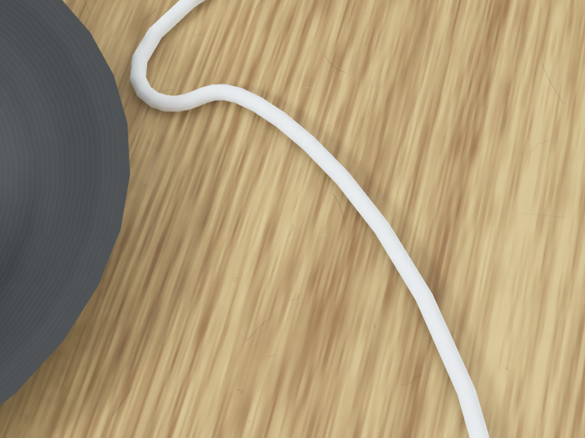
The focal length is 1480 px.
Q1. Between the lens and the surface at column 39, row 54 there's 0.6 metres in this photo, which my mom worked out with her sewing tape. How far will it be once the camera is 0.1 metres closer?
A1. 0.5 metres

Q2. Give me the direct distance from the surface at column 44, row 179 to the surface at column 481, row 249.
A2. 0.171 metres

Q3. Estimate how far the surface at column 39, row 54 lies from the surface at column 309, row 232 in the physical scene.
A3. 0.134 metres

